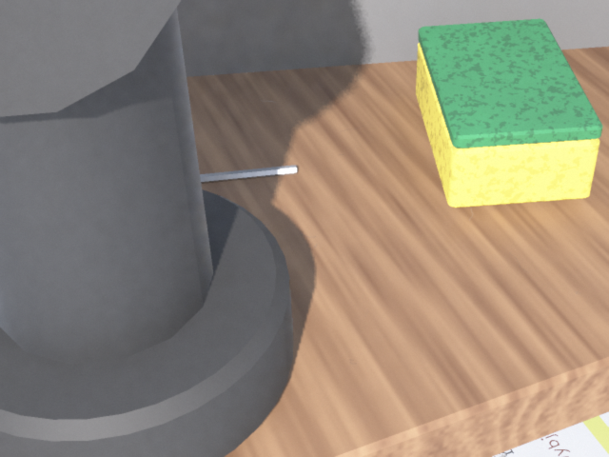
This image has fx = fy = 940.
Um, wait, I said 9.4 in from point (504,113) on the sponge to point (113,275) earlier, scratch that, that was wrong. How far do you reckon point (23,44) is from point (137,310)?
3.7 in.

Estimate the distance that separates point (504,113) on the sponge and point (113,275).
6.9 in.

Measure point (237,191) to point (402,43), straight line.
4.9 in.

